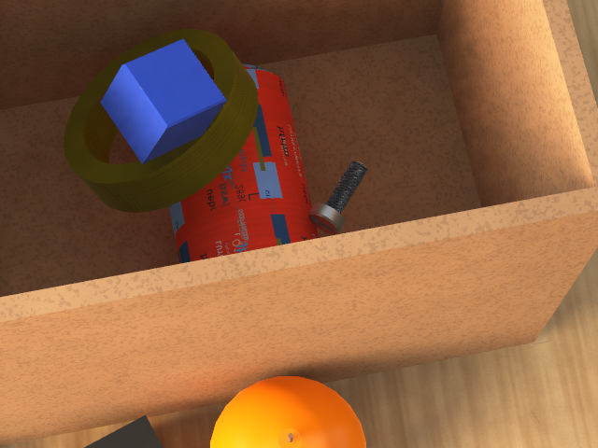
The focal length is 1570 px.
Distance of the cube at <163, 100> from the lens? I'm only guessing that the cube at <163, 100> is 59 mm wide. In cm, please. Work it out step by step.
Real size ≈ 4.9 cm
Edges: (119, 129), (205, 70)
Size in the image = √((205 − 119)² + (129 − 70)²) = 104 px
Distance from the camera = focal length × real size / size in the image = 1570 × 4.9 / 104 = 74.0 cm
